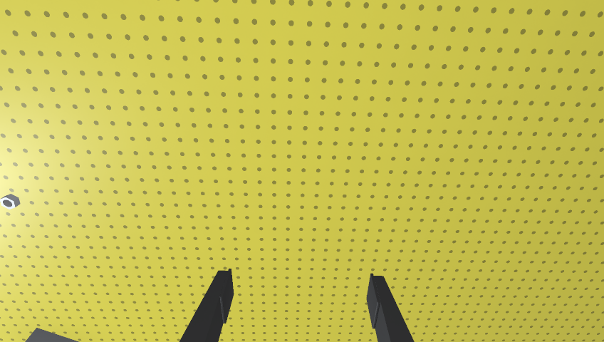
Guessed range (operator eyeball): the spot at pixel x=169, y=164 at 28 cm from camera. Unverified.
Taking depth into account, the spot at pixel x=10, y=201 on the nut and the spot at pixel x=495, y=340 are 46 cm apart.
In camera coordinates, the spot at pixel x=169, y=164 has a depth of 22.5 cm.
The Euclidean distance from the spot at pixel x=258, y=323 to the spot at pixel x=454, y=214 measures 20.9 cm.
